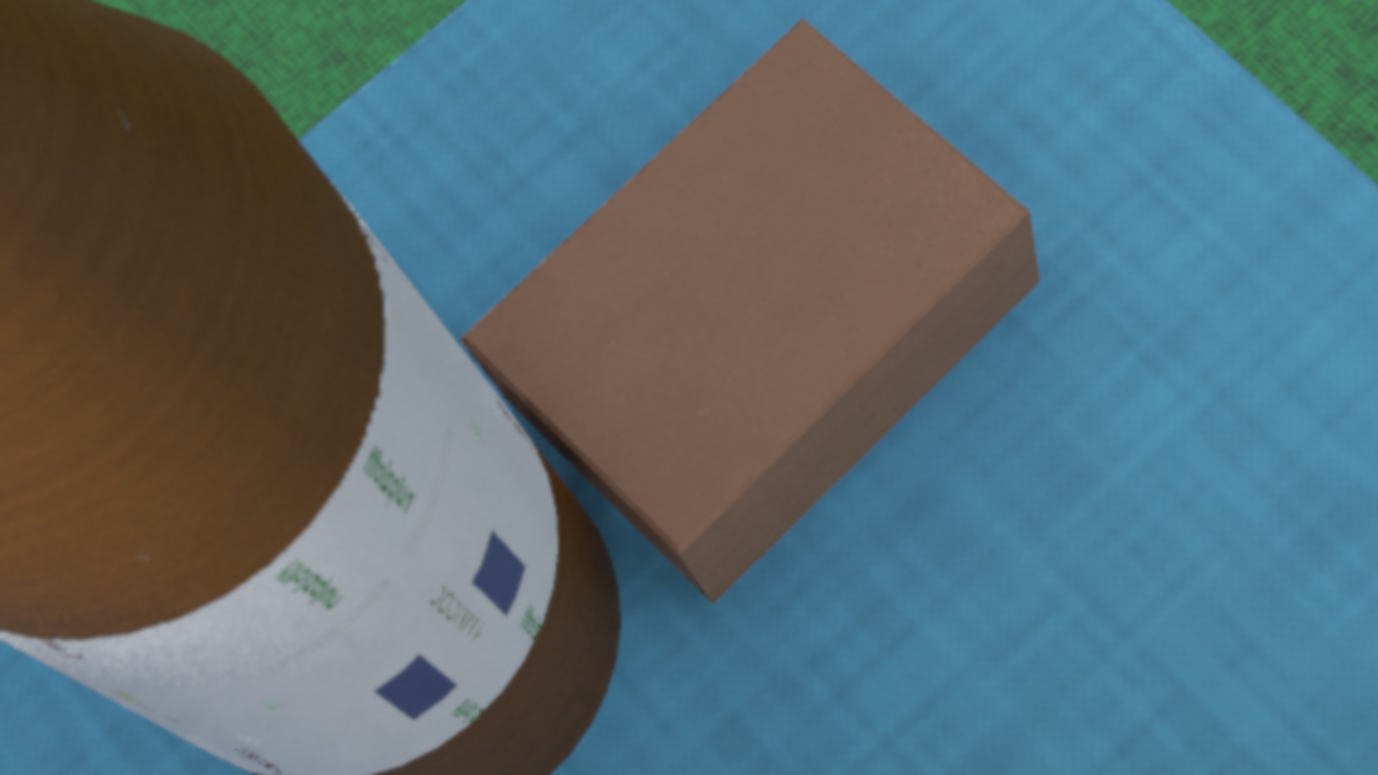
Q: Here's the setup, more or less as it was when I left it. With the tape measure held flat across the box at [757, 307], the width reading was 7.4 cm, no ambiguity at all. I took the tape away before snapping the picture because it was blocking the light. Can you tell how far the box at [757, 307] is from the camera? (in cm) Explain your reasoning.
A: True size = 7.4 cm (from the question)
Endpoints: (583, 474), (932, 130)
Size in pixels = √((932 - 583)² + (474 - 130)²) = 490 px
Focal length ≈ 2410 px
Depth = focal length · true size / size in pixels = 2410 · 7.4 / 490 = 36.4 cm
